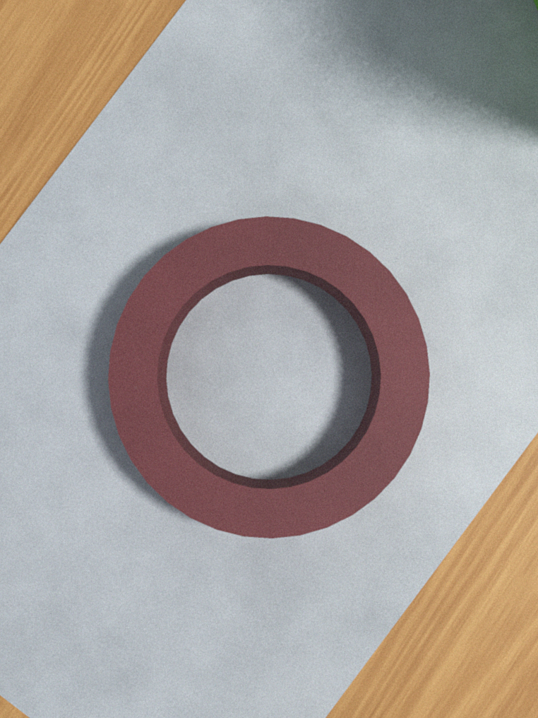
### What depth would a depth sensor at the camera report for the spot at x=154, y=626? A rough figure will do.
Approximately 29 cm

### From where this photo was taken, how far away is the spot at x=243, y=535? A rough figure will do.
Approximately 26 cm

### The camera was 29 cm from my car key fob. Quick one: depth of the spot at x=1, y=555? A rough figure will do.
Approximately 29 cm

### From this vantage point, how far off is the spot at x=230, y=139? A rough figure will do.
Approximately 29 cm

